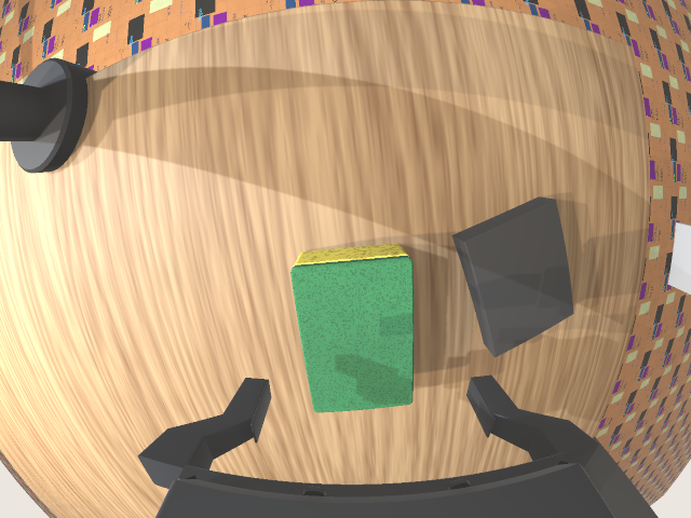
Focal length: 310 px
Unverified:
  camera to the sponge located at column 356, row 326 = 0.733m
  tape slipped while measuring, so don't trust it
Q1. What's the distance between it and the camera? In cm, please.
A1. 15.5

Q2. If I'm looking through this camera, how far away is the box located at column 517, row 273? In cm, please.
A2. 16.6

